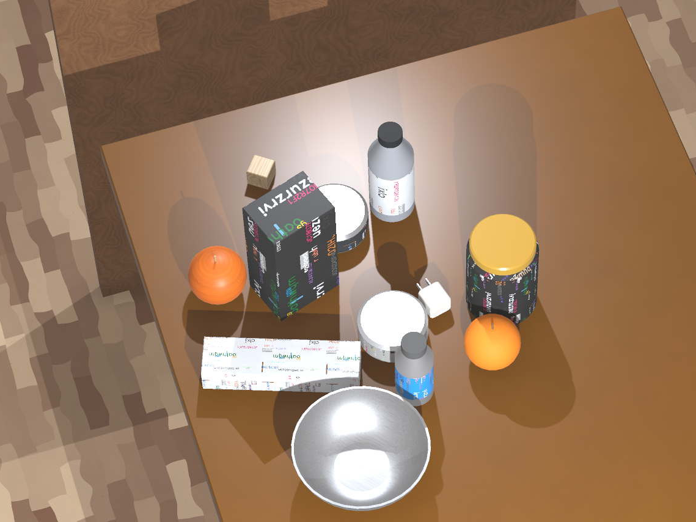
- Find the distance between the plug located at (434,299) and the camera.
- 3.75 m
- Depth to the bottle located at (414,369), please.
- 3.63 m
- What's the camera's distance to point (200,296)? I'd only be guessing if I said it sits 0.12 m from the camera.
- 3.75 m
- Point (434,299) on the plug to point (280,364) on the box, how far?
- 0.21 m
